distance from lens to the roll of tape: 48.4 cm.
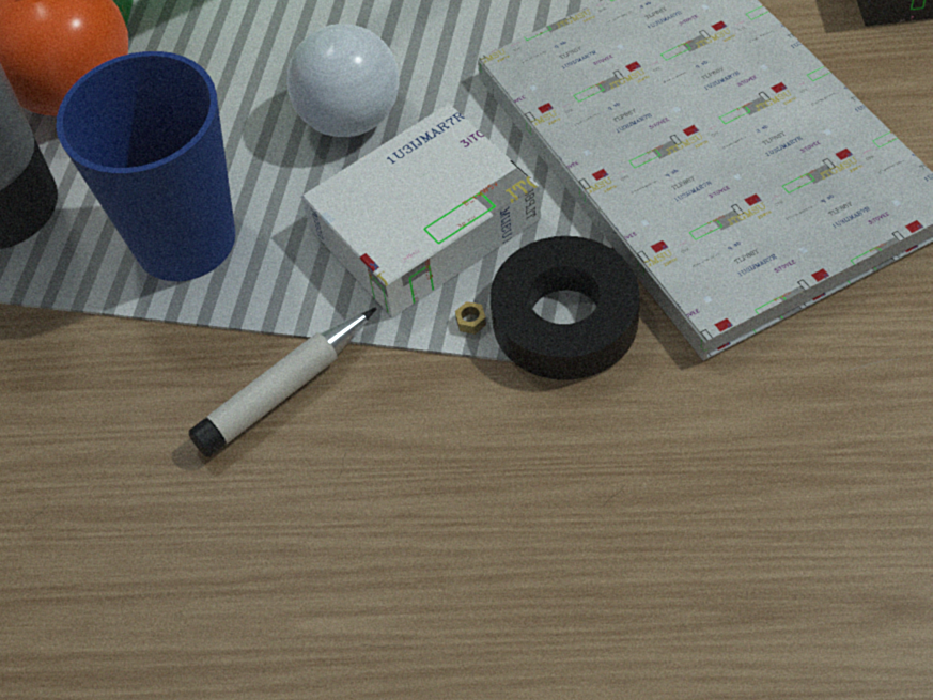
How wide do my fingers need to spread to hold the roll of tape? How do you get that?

Depth = 48.4 cm (from the question)
Opposite edges: (492, 314), (638, 301)
Size in the image = sqrt((638 - 492)^2 + (314 - 301)^2) = 147 px
Focal length ≈ 1500 px
Physical size = depth * size in the image / focal length = 48.4 * 147 / 1500 = 4.7 cm
